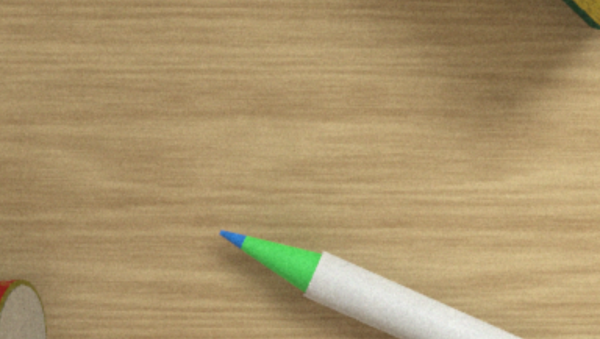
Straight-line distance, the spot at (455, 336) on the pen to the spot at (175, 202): 0.068 m.
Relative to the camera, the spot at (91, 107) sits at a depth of 0.19 m.
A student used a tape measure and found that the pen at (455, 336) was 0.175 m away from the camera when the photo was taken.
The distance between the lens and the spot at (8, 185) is 0.191 m.
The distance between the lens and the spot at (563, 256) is 0.182 m.
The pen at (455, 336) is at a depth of 0.175 m.
